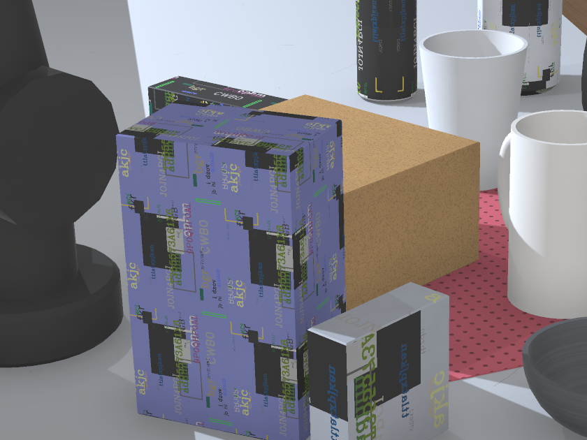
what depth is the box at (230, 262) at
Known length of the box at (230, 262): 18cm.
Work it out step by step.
True size = 18.0 cm (given)
Opposite edges: (228, 106), (235, 433)
Size in the image = sqrt((235 - 228)**2 + (433 - 106)**2) = 327 px
Focal length ~ 1630 px
Distance = focal length * true size / size in the image = 1630 * 18.0 / 327 = 89.7 cm
